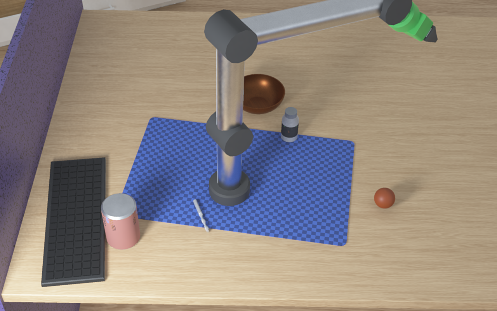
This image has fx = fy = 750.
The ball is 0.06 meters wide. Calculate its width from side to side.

0.06 meters

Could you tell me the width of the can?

0.09 meters

